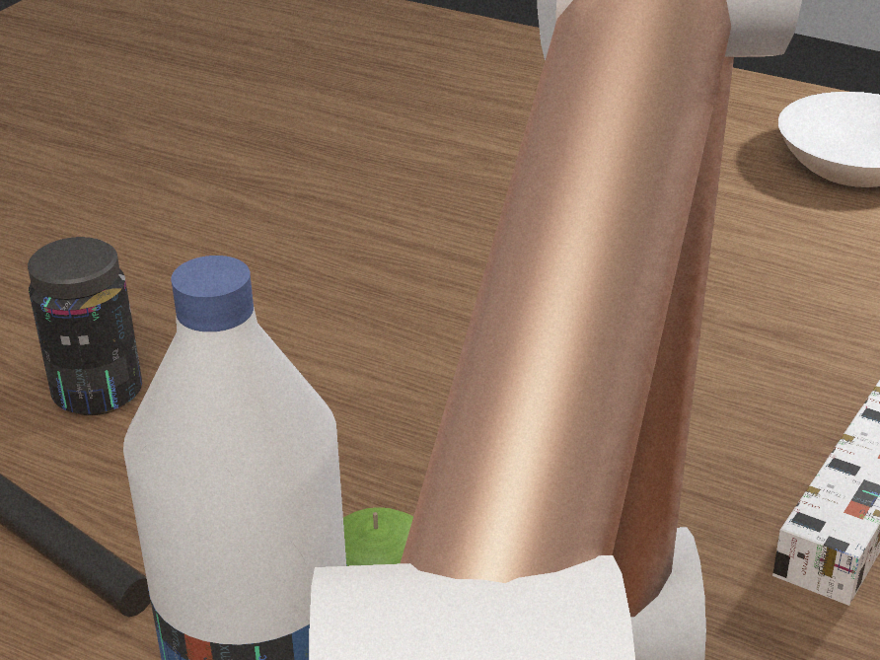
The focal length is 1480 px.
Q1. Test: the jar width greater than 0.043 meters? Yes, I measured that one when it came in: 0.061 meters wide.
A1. yep

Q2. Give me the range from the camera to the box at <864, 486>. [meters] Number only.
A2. 0.894

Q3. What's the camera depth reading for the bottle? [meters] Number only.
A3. 0.594

